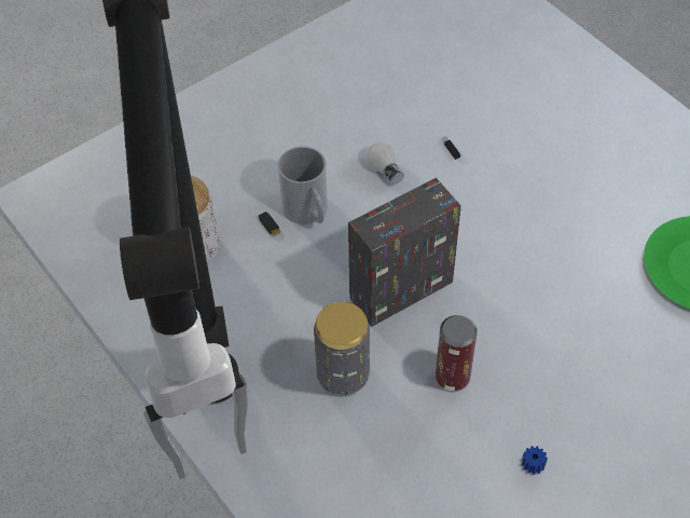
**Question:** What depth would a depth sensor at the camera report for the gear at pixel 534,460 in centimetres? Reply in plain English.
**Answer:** It's about 160.5 centimeters away.

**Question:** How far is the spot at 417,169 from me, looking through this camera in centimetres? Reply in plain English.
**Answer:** It's about 195.1 centimeters away.

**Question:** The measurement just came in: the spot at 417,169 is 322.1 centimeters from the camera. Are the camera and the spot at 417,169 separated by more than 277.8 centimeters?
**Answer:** yep

